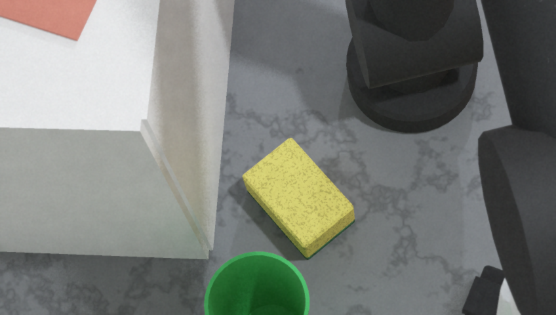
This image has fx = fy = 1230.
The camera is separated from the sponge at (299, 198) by 104.1 centimeters.
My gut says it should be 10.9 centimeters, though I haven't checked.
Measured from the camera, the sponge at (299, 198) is 104.1 centimeters away.
